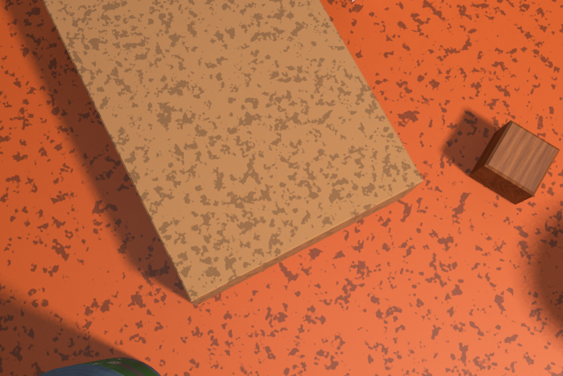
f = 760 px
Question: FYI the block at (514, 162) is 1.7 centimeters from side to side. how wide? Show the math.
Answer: Real size = 1.7 cm (as stated)
So the width is 1.7 cm.
